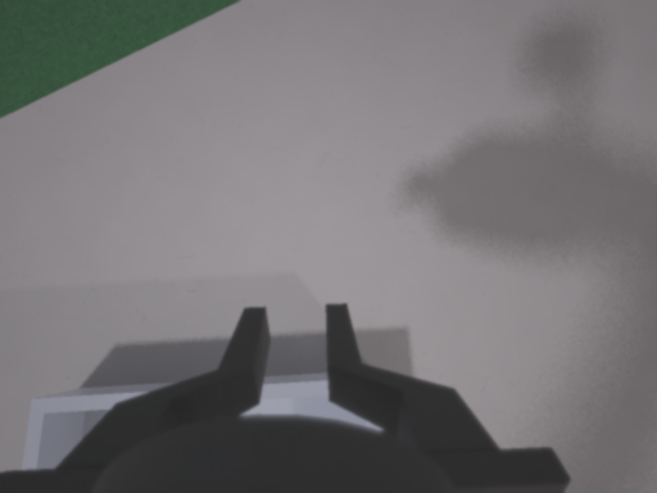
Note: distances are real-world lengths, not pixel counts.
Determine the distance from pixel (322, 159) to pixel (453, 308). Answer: 14.6 centimetres
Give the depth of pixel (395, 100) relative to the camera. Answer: 27.6 centimetres
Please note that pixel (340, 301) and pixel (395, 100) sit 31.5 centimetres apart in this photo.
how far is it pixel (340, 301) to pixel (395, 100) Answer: 31.5 centimetres
